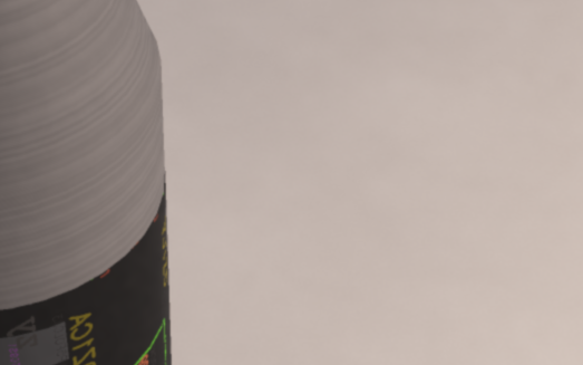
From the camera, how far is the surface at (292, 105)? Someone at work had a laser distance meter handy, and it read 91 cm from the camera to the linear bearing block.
about 42.1 cm
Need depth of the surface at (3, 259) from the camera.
about 19.1 cm
